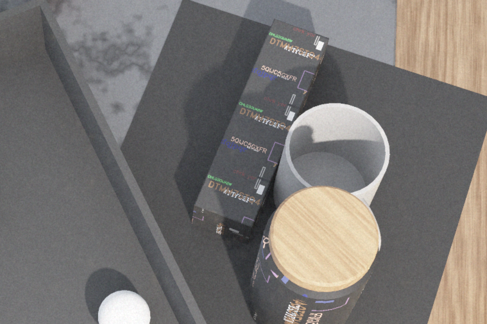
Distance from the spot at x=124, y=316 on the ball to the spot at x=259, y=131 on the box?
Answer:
18.7 cm
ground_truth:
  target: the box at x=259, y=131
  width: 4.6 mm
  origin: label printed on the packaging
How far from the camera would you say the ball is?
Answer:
95.1 cm
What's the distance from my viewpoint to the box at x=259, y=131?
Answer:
100.6 cm
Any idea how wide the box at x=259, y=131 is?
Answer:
It looks closer to 4.6 cm, so I'd double-check that 4.6 mm.
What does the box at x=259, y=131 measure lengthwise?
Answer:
18.4 cm
